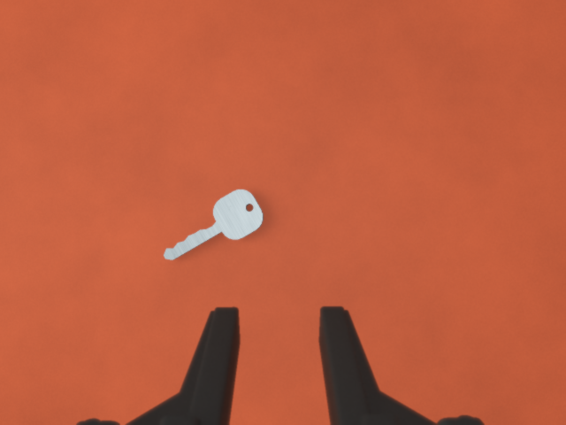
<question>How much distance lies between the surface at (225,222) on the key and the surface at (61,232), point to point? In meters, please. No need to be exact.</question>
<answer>0.09 metres</answer>
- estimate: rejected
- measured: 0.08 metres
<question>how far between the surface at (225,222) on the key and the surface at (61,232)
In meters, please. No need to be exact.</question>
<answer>0.08 metres</answer>
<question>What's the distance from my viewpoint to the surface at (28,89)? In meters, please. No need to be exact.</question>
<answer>0.19 metres</answer>
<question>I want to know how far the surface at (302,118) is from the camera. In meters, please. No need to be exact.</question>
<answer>0.18 metres</answer>
